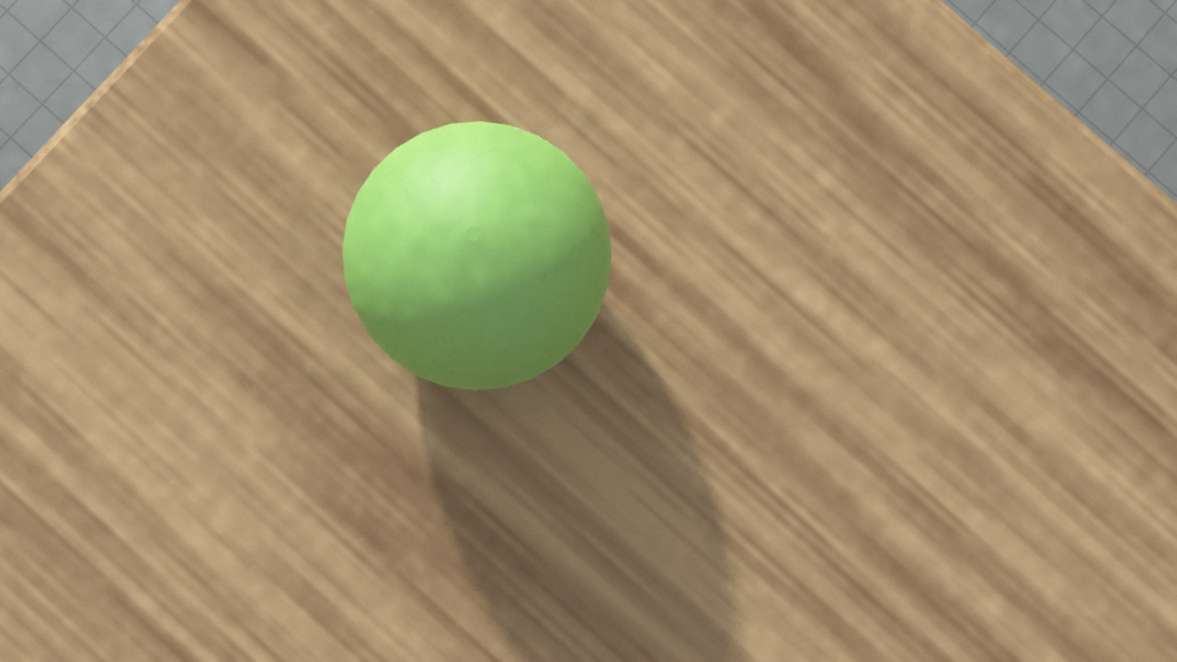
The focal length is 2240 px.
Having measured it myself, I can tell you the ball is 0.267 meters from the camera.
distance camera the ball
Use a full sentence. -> The distance from the camera to the ball is 0.267 meters.
